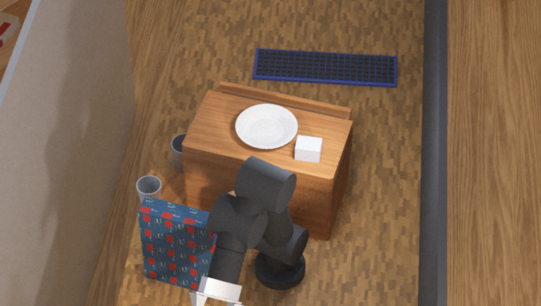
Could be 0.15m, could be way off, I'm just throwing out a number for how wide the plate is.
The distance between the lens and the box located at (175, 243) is 2.8m.
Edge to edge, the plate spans 0.16m.
